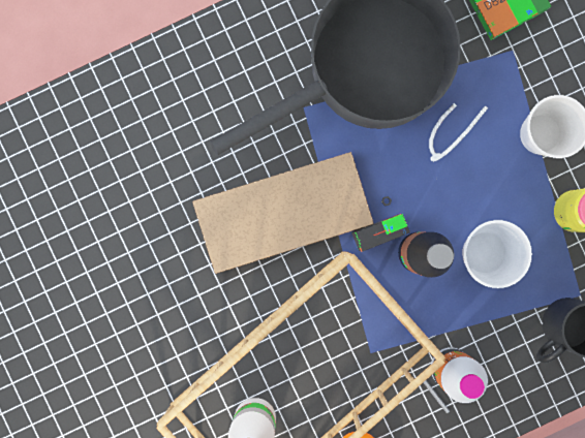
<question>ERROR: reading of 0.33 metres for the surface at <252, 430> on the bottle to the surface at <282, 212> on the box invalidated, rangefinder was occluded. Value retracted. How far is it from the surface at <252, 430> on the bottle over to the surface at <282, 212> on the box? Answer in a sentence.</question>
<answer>The 3D distance between the surface at <252, 430> on the bottle and the surface at <282, 212> on the box comes to 0.32 metres.</answer>
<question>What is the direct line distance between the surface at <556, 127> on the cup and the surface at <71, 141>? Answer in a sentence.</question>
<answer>In the real scene, the surface at <556, 127> on the cup and the surface at <71, 141> are separated by 0.7 metres, point to point.</answer>
